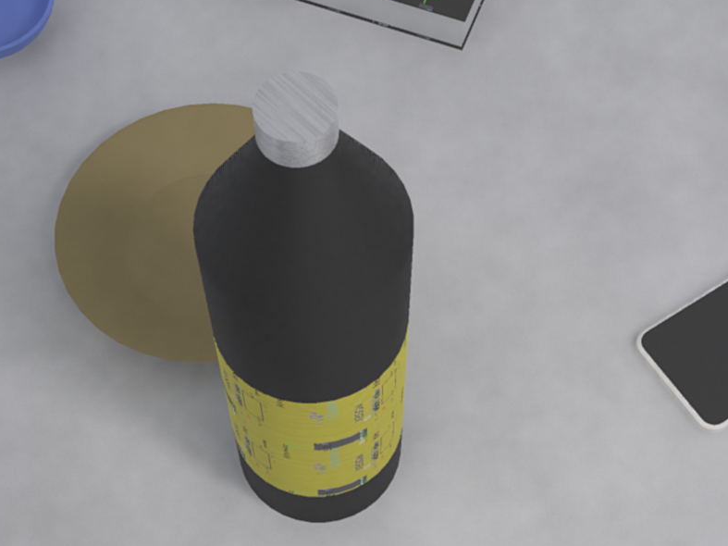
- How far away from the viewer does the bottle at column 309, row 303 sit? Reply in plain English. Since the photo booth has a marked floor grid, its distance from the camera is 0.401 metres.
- That's 0.401 metres.
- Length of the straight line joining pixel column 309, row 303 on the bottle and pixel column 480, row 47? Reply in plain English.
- It comes to 0.298 metres.
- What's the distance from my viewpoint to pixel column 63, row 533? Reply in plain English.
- Depth: 0.553 metres.
